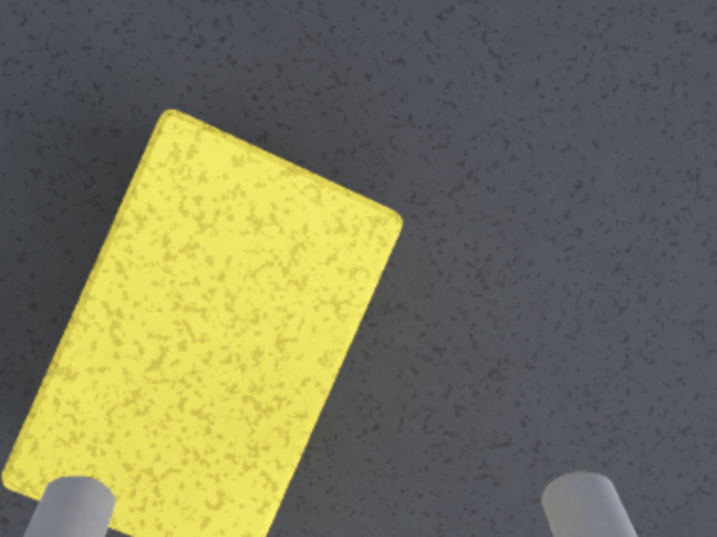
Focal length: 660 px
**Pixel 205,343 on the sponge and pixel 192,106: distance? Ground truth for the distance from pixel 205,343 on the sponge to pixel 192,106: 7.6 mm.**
Roughly 7.6 centimeters. The 7.6 mm figure must have the wrong number or unit.

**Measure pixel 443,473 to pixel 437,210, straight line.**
8.1 centimeters

